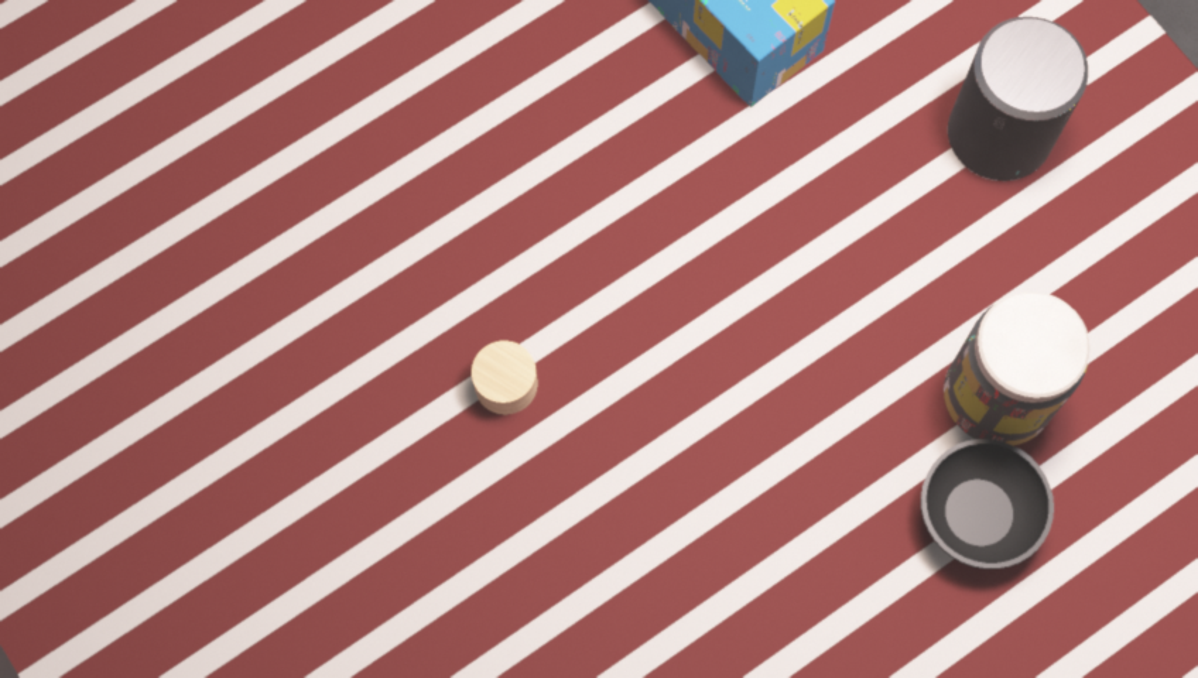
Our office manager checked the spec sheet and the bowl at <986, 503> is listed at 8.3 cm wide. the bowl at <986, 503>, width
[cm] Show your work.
True span ≈ 8.3 cm, as given
Answer: 8.3 cm
